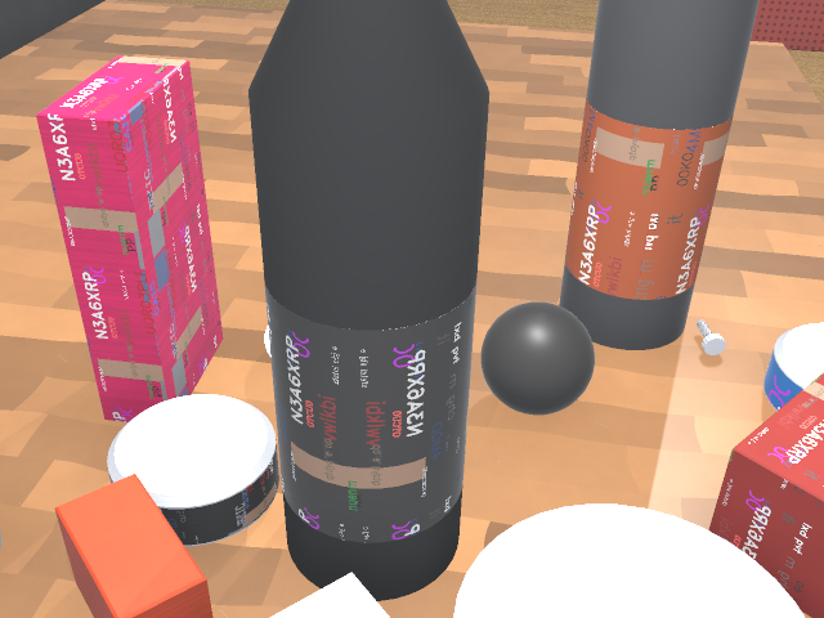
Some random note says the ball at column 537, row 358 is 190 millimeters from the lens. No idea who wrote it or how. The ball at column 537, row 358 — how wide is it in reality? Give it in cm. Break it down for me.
Distance from the camera ≈ 50.6 cm
Endpoints: (497, 318), (578, 398)
Span in the image = √((578 - 497)² + (398 - 318)²) = 114 px
Focal length ≈ 880 px
Physical span = distance from the camera · span in the image / focal length = 50.6 · 114 / 880 = 6.6 cm
